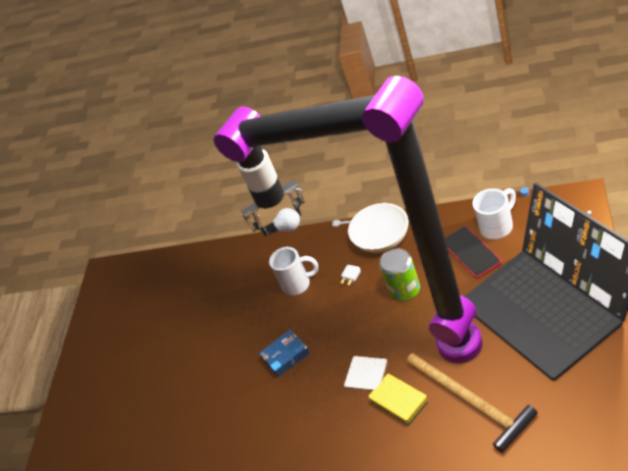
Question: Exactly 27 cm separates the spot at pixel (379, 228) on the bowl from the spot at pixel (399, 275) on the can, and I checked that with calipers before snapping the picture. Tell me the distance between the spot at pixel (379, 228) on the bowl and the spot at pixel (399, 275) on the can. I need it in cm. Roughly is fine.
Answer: It comes to 27 cm.

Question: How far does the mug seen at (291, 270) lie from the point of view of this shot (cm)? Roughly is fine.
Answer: It's 218 cm away.

